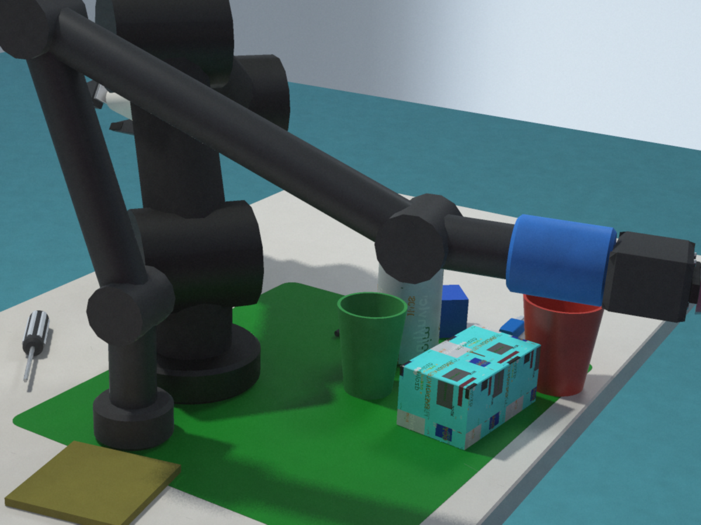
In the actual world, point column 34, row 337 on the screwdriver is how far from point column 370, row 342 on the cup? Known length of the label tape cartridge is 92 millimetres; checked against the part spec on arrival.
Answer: About 346 millimetres
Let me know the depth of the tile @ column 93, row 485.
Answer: About 1015 millimetres
